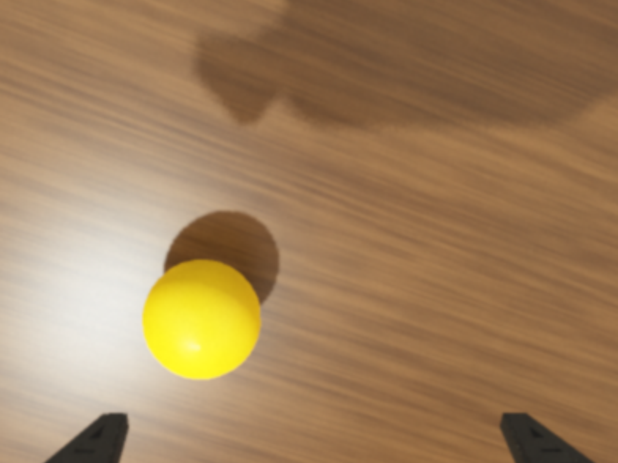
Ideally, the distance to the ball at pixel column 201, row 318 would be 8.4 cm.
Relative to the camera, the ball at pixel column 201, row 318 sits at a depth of 21.6 cm.
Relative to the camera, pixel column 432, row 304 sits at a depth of 26.6 cm.
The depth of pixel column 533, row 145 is 24.8 cm.
